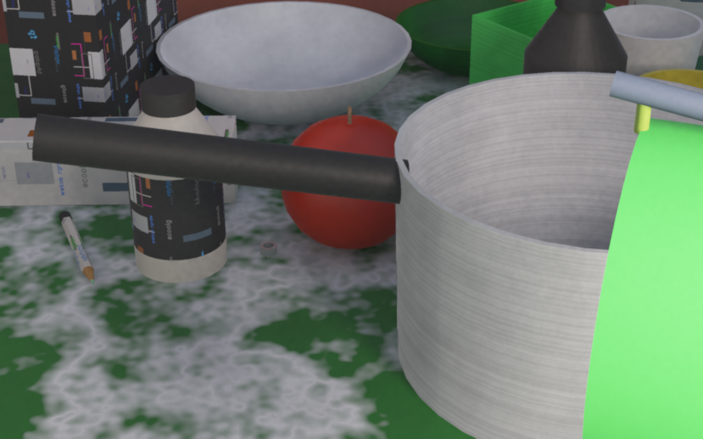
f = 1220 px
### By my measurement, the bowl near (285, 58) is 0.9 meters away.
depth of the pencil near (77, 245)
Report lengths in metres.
0.668 meters

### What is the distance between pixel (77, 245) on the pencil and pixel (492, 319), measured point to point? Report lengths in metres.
0.27 meters

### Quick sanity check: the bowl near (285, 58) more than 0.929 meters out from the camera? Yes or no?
no

